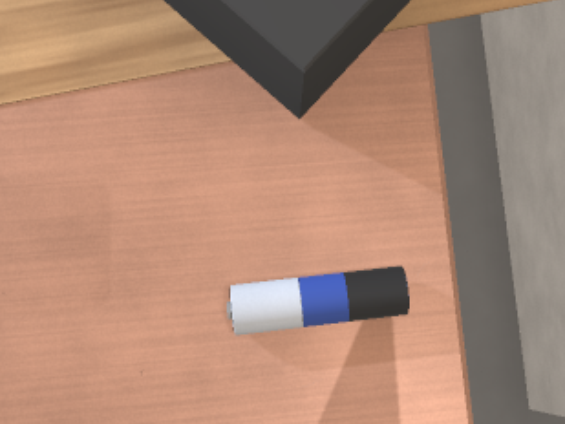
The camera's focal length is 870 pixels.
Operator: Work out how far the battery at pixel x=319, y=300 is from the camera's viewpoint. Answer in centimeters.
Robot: Roughly 24.2 centimeters from the viewpoint.
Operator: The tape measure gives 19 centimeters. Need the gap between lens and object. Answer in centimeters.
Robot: It's 19 centimeters away.
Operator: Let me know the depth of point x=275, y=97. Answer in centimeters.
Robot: 20.7 centimeters.
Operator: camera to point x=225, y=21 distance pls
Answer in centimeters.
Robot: 18.4 centimeters.
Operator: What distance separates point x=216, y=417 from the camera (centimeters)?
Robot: 19.7 centimeters from the camera.
